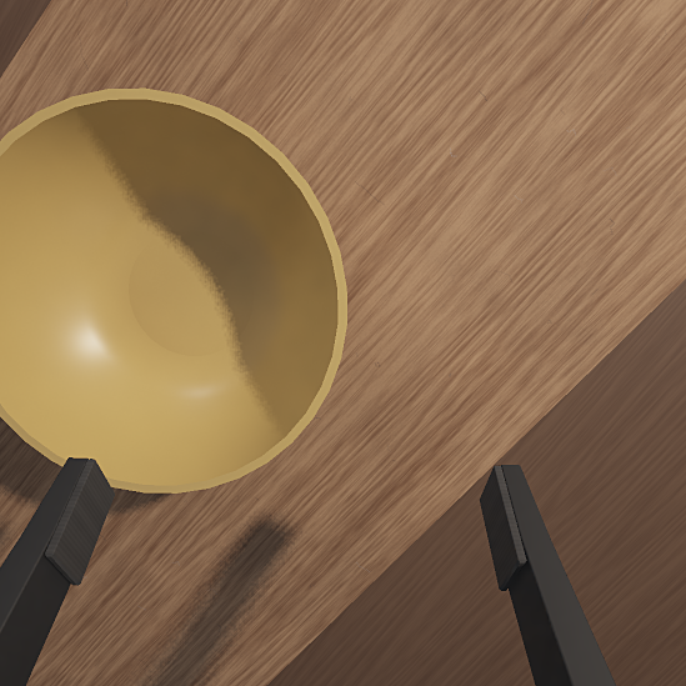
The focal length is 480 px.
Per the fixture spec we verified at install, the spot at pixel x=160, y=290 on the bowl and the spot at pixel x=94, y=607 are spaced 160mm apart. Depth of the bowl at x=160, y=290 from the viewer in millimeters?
197mm

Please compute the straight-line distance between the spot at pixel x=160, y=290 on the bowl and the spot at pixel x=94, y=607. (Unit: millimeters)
160mm

